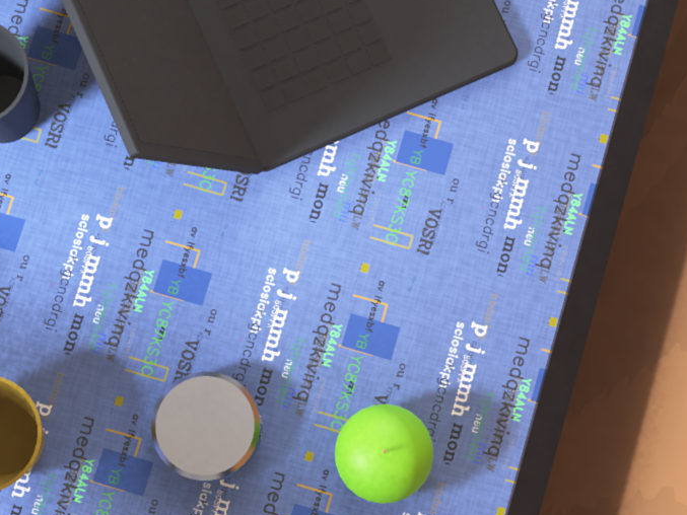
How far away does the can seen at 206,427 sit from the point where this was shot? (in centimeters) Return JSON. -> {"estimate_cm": 125}
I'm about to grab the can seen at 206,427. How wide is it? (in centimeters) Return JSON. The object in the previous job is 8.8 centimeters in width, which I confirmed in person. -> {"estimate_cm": 9}
